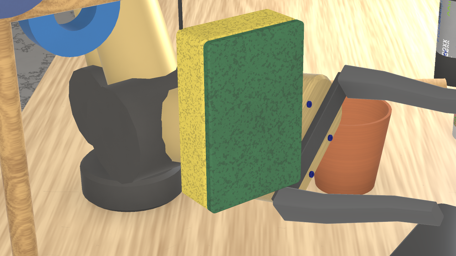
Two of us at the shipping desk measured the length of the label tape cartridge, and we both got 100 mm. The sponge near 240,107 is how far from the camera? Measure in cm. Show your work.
True span ≈ 11.2 cm
Opposite edges: (239, 15), (246, 201)
Span in pixels = √((246 − 239)² + (201 − 15)²) = 186 px
Focal length ≈ 930 px
Distance from the camera = focal length × true span / span in pixels = 930 × 11.2 / 186 = 56.0 cm
